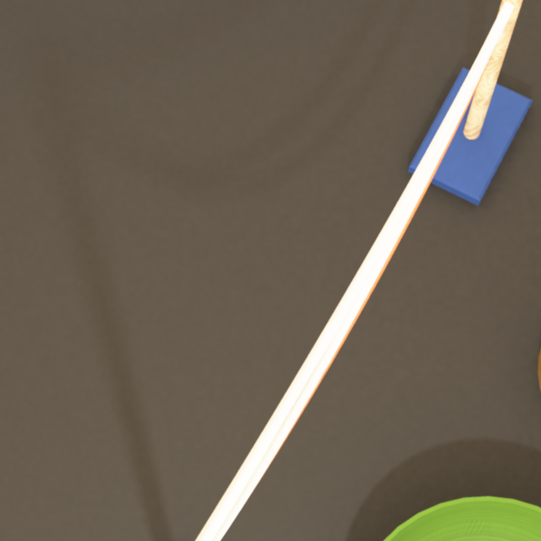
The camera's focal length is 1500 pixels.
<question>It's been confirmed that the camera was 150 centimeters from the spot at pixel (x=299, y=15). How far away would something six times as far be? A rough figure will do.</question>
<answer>900 centimeters</answer>
